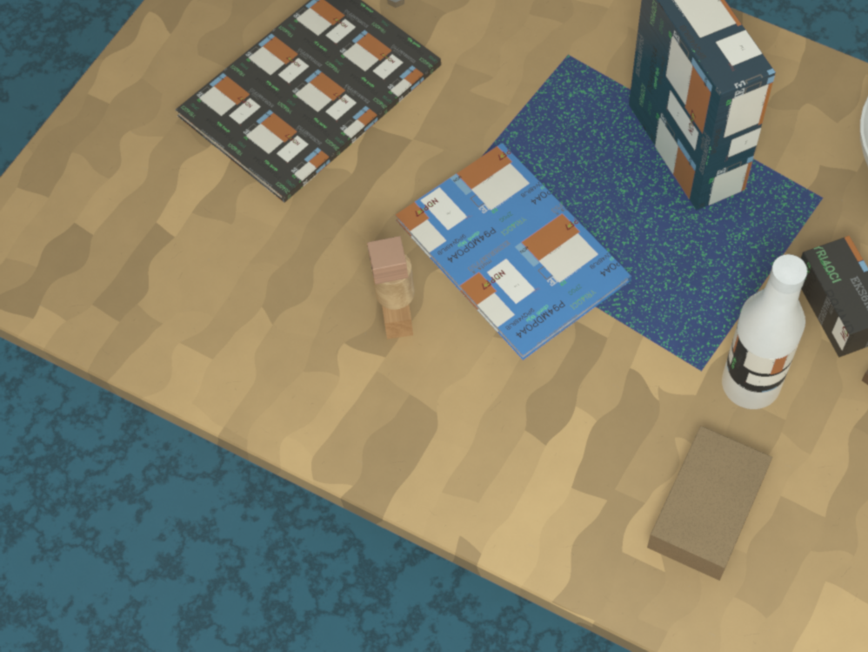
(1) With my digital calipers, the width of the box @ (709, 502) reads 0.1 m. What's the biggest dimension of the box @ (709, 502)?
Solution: about 0.17 m
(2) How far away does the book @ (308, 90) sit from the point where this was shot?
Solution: about 2.23 m
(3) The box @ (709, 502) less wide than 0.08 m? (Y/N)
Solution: N
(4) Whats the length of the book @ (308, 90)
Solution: about 0.33 m
